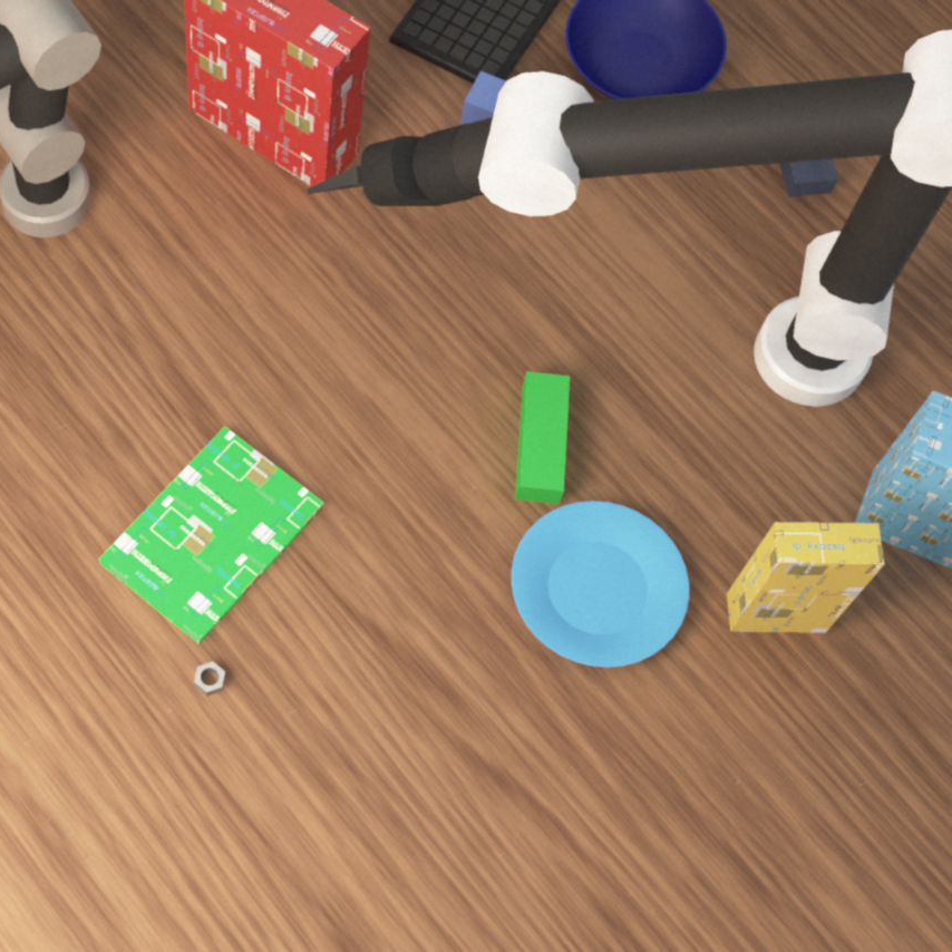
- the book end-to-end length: 0.18 m
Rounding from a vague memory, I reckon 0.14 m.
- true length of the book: 0.18 m
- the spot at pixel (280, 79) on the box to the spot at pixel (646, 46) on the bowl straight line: 0.44 m
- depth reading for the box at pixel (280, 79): 1.79 m
